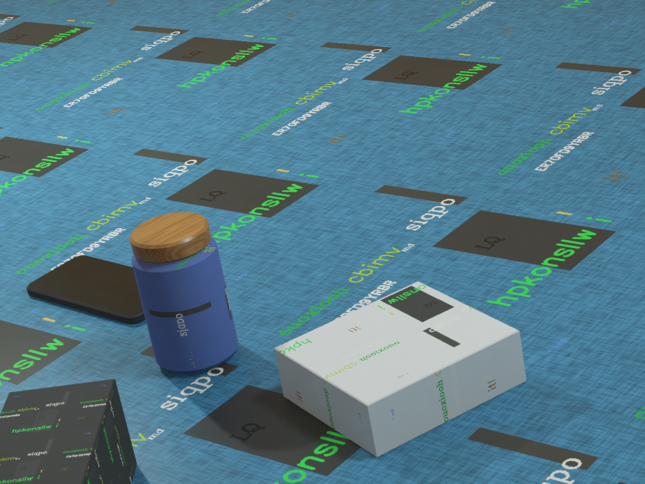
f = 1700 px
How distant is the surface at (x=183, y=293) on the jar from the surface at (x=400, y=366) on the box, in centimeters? 18.7 centimeters
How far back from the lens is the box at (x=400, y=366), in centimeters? 115.3 centimeters
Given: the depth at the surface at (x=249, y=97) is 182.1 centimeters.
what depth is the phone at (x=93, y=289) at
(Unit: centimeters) 143 centimeters
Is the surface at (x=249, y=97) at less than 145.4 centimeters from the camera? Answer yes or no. no
